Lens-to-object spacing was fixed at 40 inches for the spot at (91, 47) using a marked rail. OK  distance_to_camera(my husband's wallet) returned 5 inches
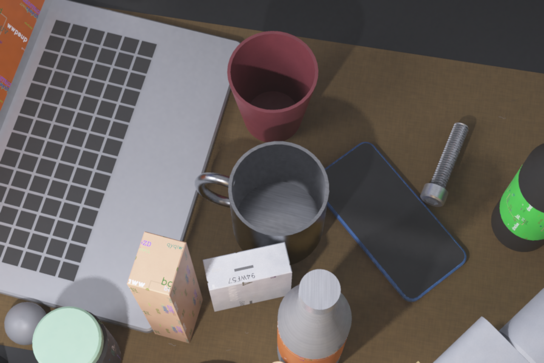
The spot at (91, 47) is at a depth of 40 inches.
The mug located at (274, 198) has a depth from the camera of 38 inches.
